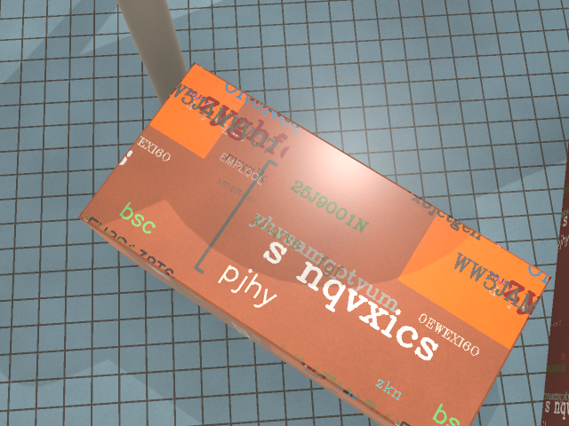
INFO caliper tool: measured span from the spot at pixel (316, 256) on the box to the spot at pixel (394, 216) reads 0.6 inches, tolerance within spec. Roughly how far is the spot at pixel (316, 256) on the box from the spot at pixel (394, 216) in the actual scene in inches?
0.6 inches
